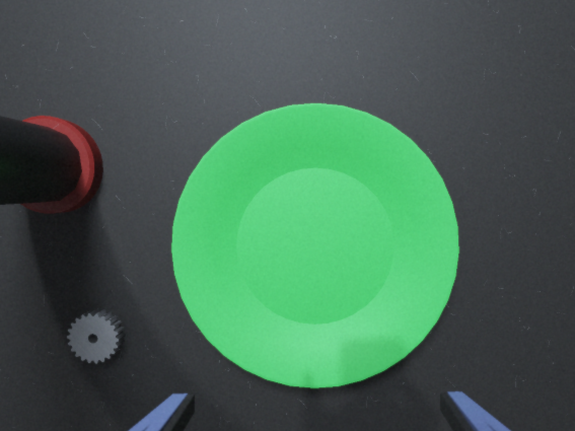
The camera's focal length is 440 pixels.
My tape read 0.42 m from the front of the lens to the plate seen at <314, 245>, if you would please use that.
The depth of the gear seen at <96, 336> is 0.443 m.
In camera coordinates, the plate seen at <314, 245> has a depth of 0.42 m.
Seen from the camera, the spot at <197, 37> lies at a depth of 0.42 m.
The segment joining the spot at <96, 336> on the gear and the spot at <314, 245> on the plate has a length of 0.236 m.
